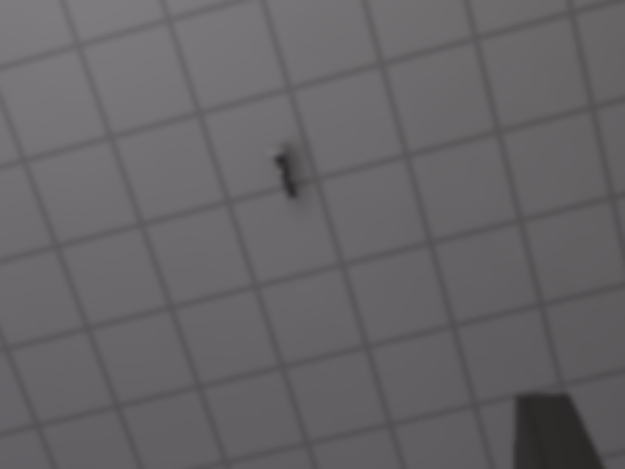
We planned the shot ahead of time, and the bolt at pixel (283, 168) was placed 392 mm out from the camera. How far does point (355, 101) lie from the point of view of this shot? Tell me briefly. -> Depth: 383 mm.
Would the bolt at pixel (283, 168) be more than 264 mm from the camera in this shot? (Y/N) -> Y
